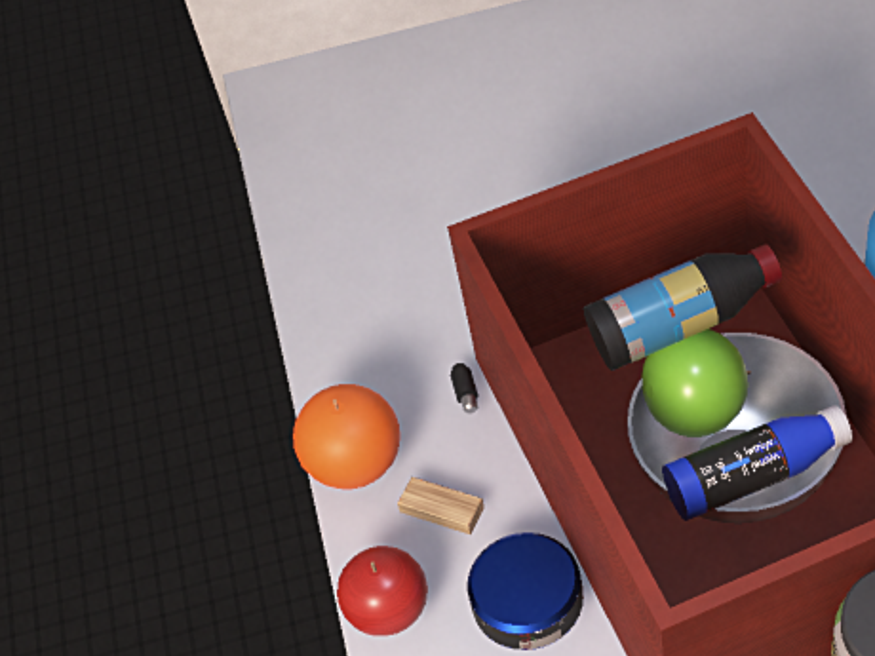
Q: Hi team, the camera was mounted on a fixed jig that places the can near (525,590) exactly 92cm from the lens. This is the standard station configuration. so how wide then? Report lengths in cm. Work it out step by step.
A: Depth = 92.0 cm (your figure)
Edge pixels: (468, 591), (583, 591)
Apparent span = 583 - 468 = 115 px
Focal length: about 1600 px
Physical span = depth * apparent span / focal length = 92.0 * 115 / 1600 = 6.6 cm
